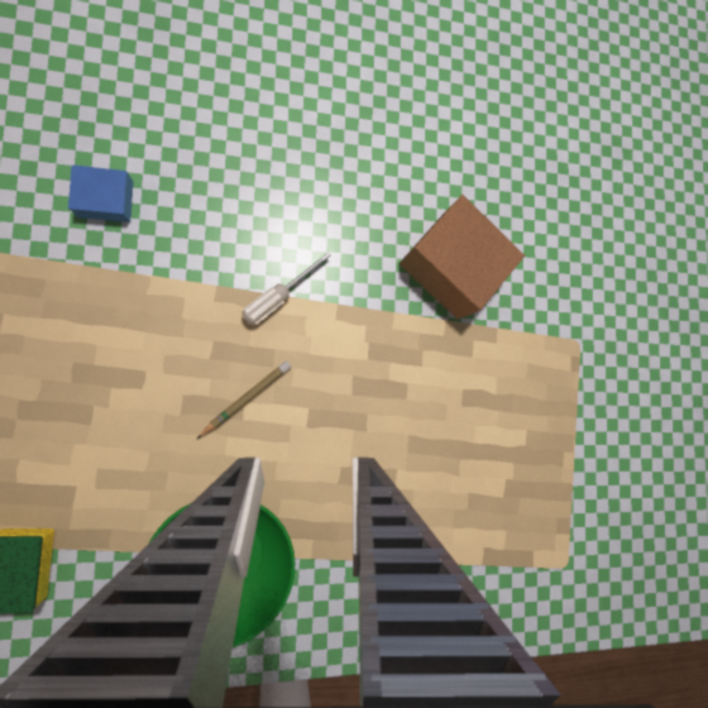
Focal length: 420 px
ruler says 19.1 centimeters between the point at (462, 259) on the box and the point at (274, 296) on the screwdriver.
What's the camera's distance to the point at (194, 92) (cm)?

44.3 centimeters

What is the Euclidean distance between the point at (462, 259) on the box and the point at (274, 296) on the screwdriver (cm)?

19.1 centimeters

